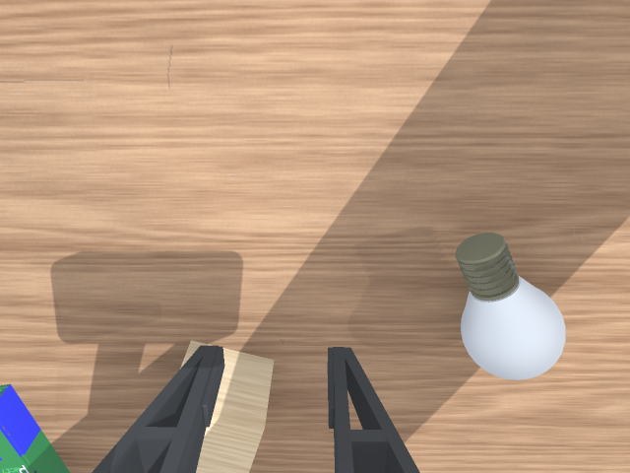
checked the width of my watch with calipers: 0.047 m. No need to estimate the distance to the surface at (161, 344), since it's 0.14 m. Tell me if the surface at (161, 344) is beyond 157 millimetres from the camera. No
